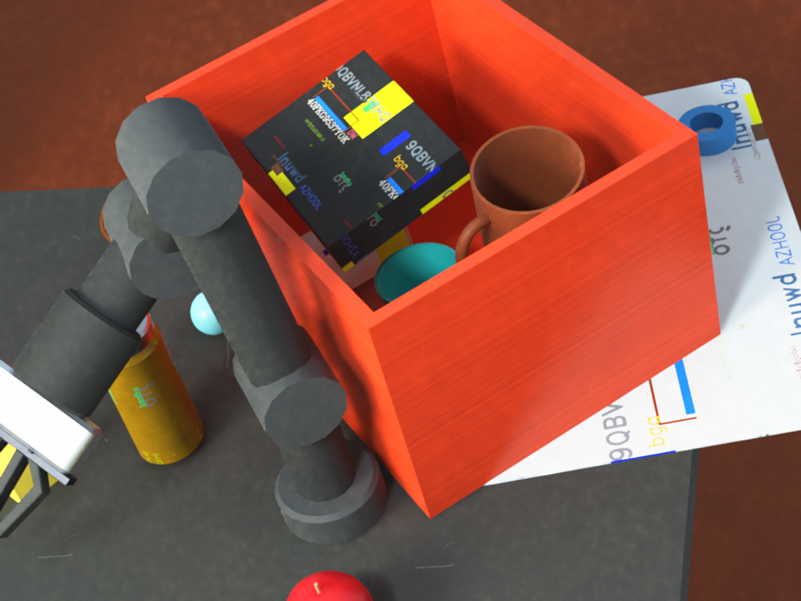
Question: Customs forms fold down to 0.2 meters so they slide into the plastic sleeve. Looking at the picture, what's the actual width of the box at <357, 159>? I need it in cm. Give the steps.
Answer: Depth ≈ 137.6 cm
Edges: (292, 206), (422, 109)
Apparent size = sqrt((422 - 292)^2 + (206 - 109)^2) = 162 px
Focal length ≈ 1600 px
Real size = depth * apparent size / focal length = 137.6 * 162 / 1600 = 13.9 cm
